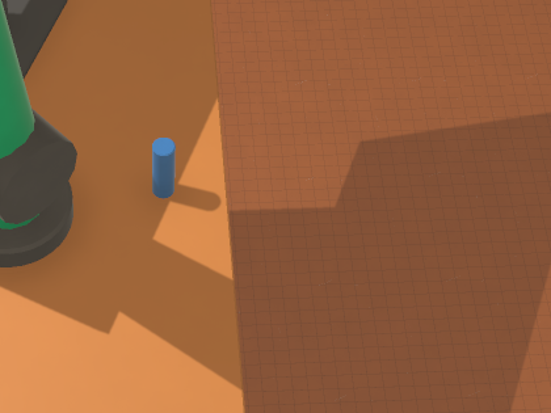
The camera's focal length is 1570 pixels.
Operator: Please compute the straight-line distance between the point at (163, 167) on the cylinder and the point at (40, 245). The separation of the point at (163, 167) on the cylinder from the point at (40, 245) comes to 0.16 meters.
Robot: Straight line: 0.16 meters.
